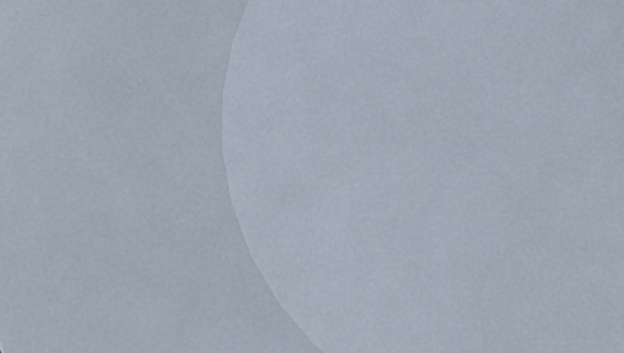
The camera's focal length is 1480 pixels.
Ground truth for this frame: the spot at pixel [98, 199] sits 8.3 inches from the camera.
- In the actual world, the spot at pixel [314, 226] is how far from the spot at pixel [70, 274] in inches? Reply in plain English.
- Straight-line distance, the spot at pixel [314, 226] to the spot at pixel [70, 274]: 1.4 inches.
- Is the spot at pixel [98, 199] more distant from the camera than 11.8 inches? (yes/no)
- no
